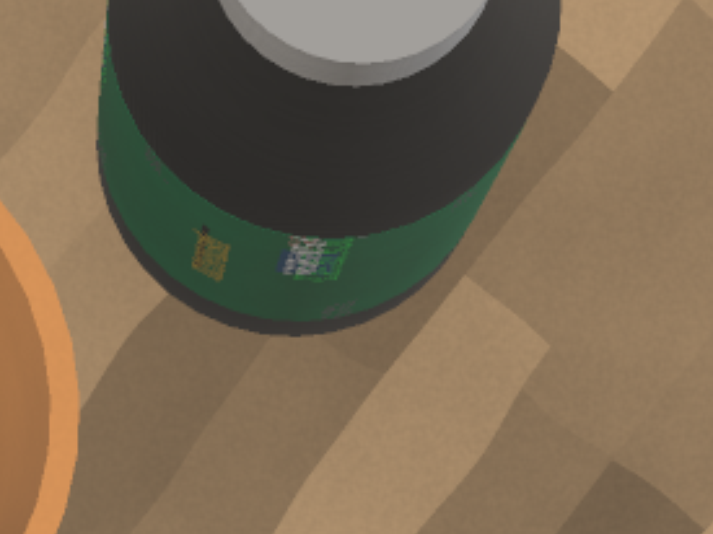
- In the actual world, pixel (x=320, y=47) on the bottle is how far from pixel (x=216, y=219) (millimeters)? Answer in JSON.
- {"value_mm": 63}
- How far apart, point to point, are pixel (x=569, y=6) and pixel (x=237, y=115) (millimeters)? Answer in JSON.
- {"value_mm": 122}
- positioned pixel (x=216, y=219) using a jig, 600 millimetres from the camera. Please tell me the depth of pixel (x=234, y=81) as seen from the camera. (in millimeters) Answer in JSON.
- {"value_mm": 564}
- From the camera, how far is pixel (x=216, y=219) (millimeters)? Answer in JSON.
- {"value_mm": 600}
